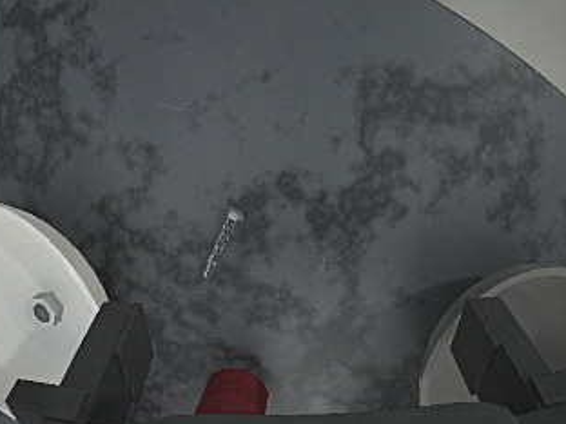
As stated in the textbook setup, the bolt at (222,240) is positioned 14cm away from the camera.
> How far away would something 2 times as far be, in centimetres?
It works out to 28cm.
